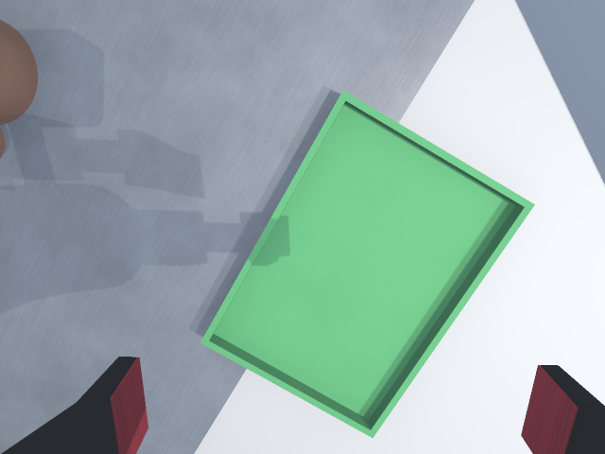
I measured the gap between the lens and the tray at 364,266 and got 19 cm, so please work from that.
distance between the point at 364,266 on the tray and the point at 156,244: 10.5 cm.
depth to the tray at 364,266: 19 cm.
